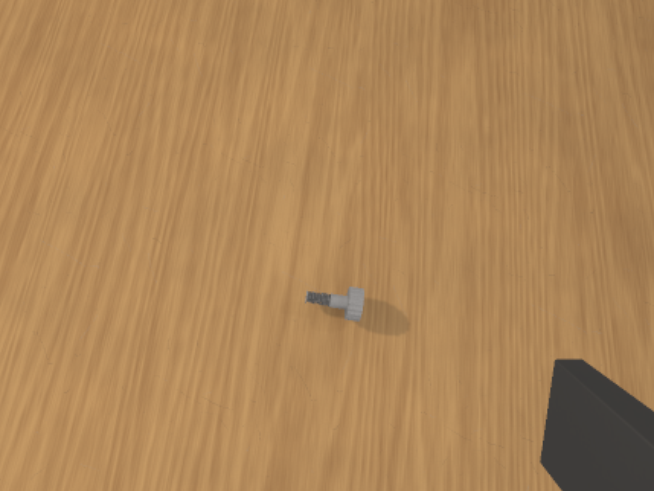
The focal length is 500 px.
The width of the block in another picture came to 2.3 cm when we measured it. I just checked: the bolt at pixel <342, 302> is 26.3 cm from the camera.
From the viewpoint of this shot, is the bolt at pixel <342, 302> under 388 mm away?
Yes
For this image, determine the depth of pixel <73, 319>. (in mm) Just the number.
257
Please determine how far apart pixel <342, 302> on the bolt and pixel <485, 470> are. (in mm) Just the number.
107
